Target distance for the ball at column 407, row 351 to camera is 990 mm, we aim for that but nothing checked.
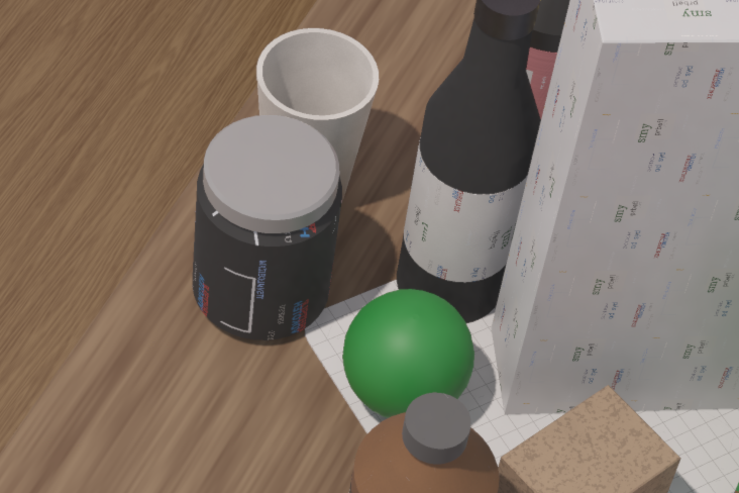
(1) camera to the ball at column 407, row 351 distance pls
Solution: about 1090 mm
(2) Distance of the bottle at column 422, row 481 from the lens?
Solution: about 974 mm
